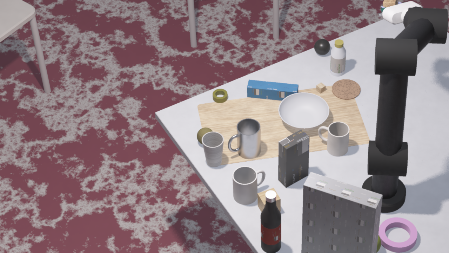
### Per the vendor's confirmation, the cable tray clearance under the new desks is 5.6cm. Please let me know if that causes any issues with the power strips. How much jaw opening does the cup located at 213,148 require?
6cm or so.

